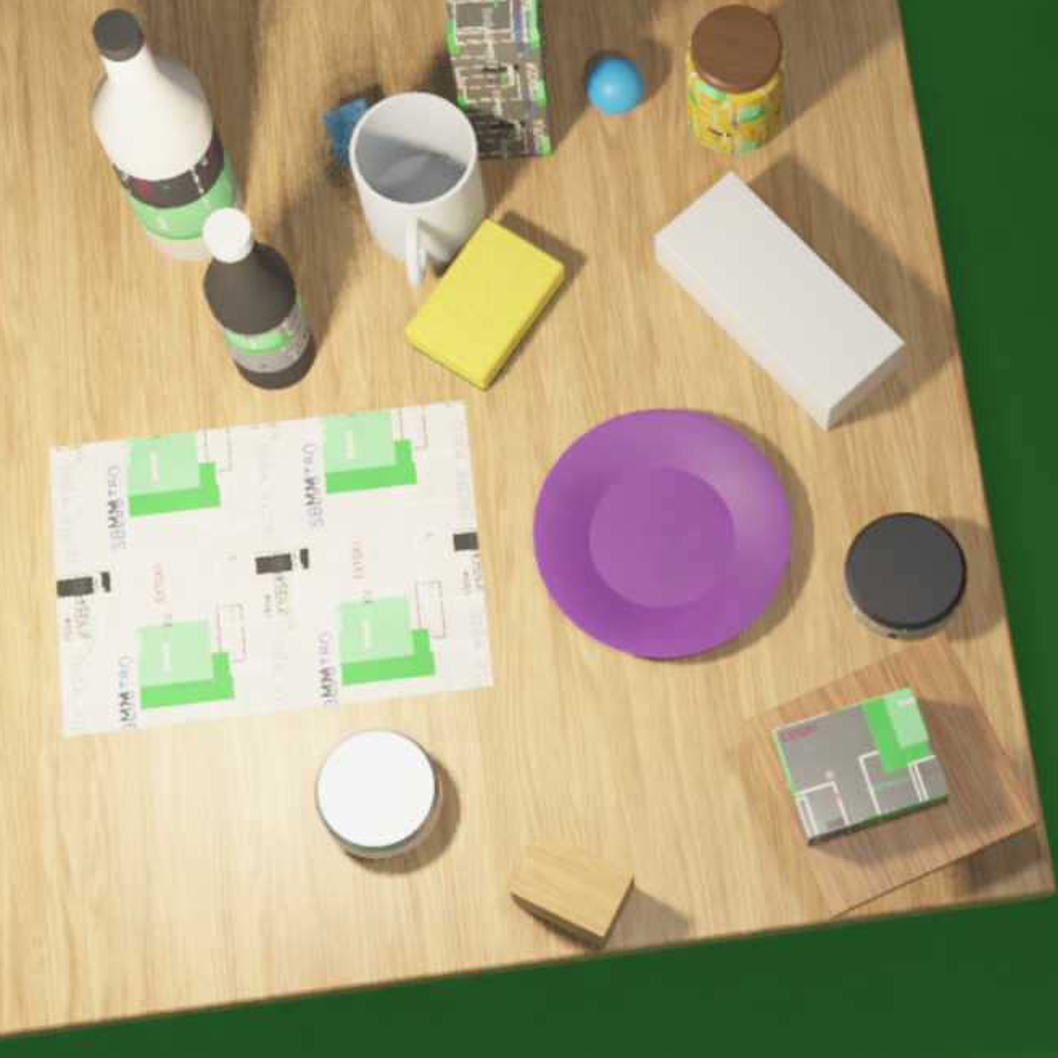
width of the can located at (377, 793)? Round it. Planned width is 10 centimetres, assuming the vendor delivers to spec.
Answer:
The can located at (377, 793): about 9 centimetres.
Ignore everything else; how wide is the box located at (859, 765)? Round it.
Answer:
Looks like 10 centimetres.
